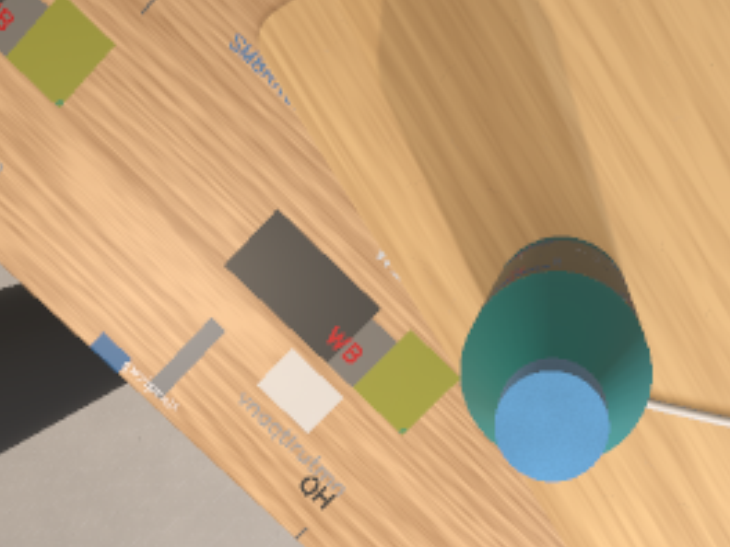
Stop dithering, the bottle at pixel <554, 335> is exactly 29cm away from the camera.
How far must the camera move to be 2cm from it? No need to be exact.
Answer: That comes to 27cm.
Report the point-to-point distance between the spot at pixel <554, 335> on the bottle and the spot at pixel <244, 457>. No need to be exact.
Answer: It comes to 27cm.
